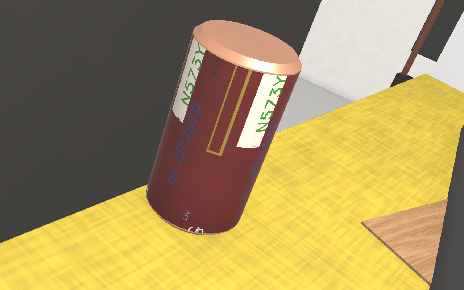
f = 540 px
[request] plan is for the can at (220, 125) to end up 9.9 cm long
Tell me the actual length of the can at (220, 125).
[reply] Maybe 13.2 cm.
